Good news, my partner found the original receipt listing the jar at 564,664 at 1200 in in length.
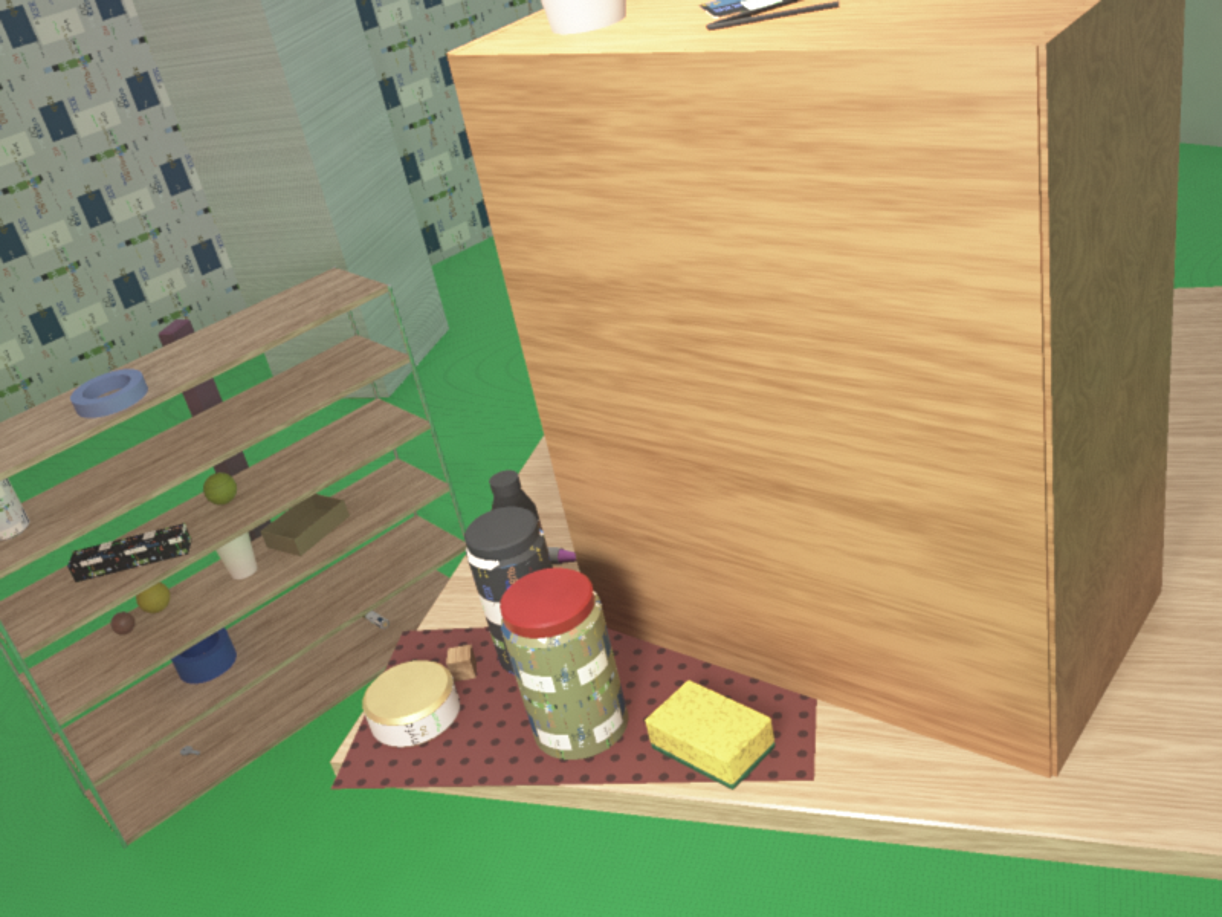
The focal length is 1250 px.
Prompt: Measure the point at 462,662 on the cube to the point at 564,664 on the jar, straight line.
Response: approximately 7.9 in

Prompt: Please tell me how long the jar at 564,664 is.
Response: It looks closer to 6.5 in, so I'd double-check that 1200 in.

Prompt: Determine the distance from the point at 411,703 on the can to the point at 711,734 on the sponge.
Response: approximately 11.1 in

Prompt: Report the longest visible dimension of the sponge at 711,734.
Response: approximately 3.8 in

